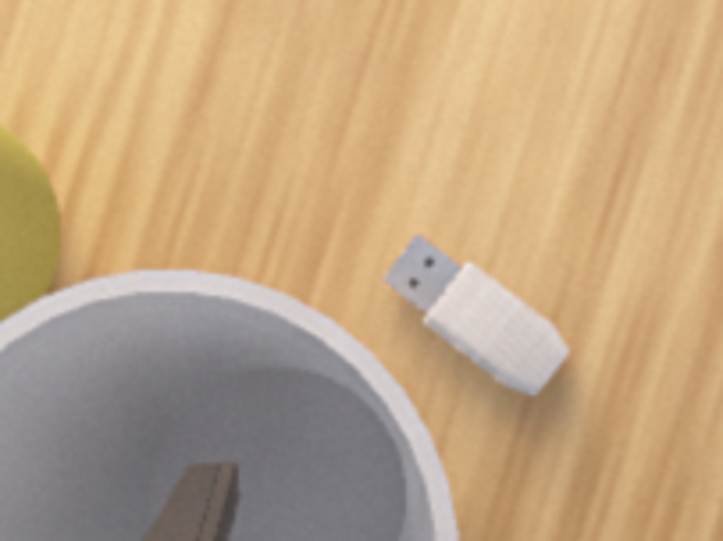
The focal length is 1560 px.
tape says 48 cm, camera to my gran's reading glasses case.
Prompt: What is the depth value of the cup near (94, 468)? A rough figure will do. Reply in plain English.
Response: Roughly 29 cm.

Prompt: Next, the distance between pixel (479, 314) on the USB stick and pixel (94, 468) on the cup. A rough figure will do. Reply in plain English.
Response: Approximately 8 cm.

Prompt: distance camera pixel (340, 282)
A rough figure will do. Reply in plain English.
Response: It's roughly 33 cm from the lens.

